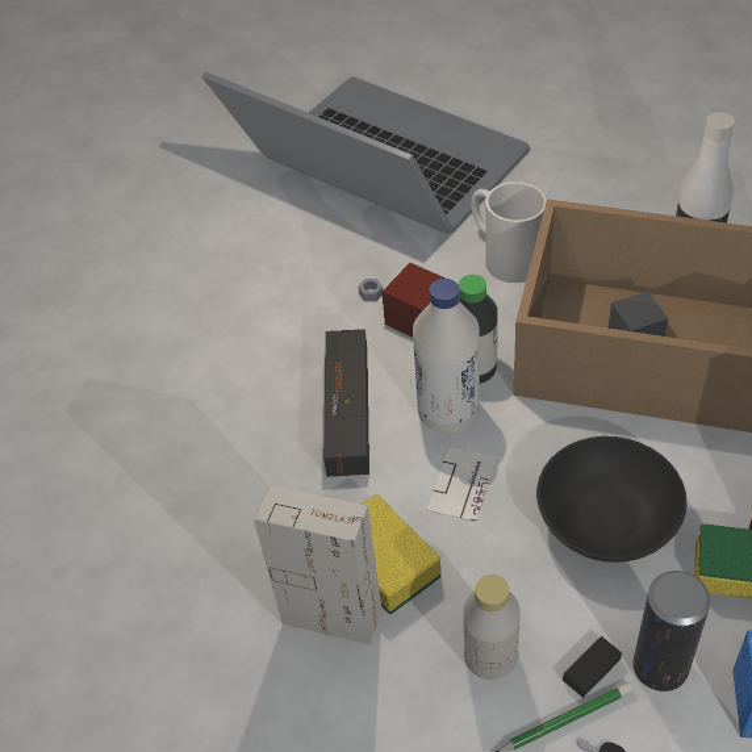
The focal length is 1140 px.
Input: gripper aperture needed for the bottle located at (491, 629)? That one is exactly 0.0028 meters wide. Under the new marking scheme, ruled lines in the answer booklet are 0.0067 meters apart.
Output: Roughly 0.047 meters. The 0.0028 meters figure must have the wrong number or unit.
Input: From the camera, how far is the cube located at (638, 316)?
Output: approximately 1.297 meters
